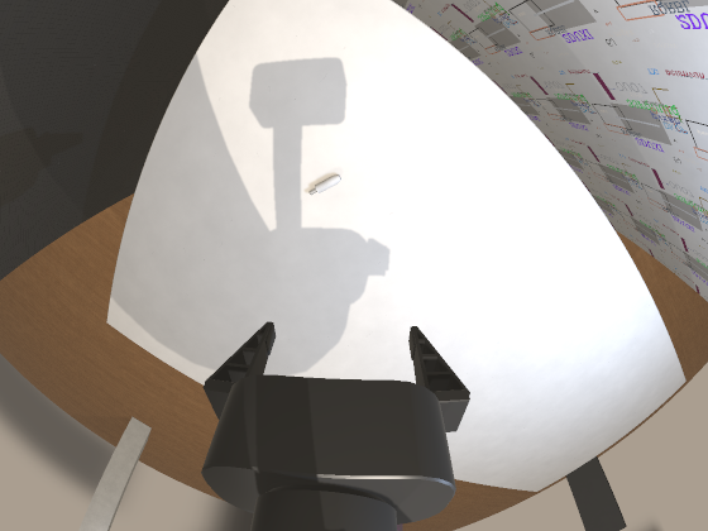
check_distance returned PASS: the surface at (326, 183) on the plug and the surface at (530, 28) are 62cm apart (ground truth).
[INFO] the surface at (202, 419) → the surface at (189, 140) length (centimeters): 251
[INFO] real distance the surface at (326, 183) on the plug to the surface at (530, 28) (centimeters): 62
